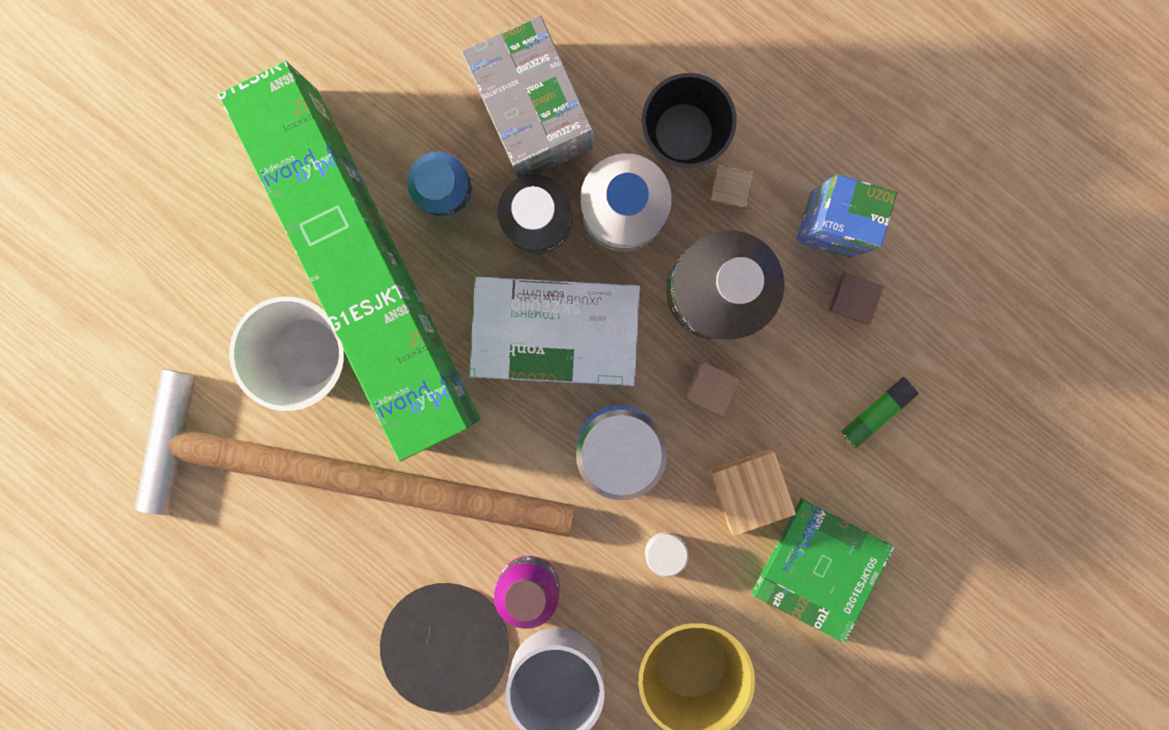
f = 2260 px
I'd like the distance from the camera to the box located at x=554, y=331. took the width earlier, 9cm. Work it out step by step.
True size ≈ 9.0 cm (as stated)
Edges: (552, 380), (557, 281)
Size in the image = √((557 − 552)² + (380 − 281)²) = 99 px
Depth = focal length × true size / size in the image = 2260 × 9.0 / 99 = 205.5 cm
